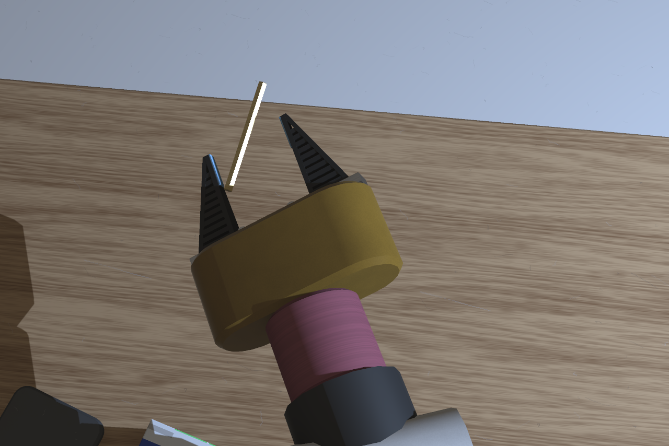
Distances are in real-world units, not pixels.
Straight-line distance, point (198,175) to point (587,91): 95 cm.
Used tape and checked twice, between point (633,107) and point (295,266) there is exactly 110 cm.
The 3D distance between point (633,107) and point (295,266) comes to 110 cm.
